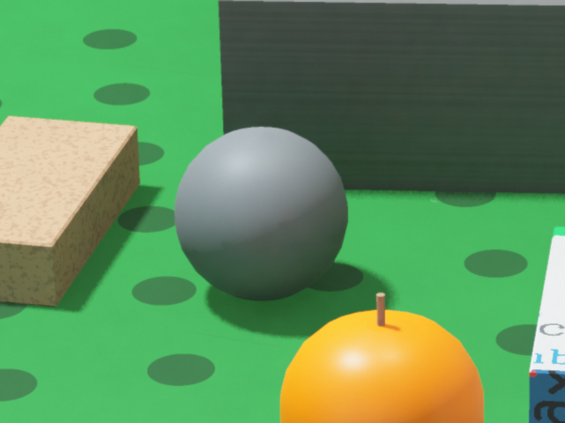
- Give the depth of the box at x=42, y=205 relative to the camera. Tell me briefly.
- About 1084 millimeters from the camera.
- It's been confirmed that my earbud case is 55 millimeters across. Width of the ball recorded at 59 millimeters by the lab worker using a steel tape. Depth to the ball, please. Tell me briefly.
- The depth is 1040 millimeters.
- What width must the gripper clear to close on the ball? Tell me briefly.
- 59 millimeters
